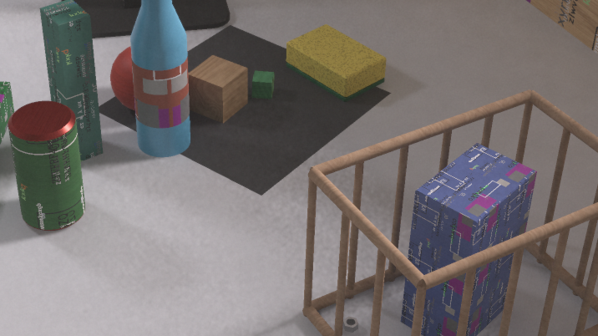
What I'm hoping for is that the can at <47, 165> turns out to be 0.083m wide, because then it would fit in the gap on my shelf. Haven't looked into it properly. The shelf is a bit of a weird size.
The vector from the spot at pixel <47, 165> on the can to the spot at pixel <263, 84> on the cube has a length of 0.331m.
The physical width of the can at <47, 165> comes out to 0.064m.
